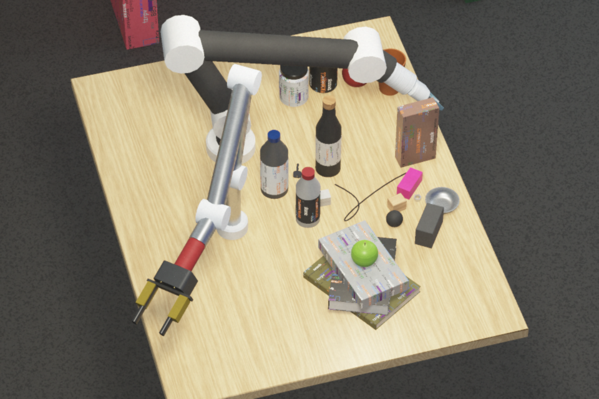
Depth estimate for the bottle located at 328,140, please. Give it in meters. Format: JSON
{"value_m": 5.2}

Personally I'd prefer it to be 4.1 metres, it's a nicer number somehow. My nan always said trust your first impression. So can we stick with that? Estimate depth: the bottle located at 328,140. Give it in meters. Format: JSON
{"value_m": 5.2}

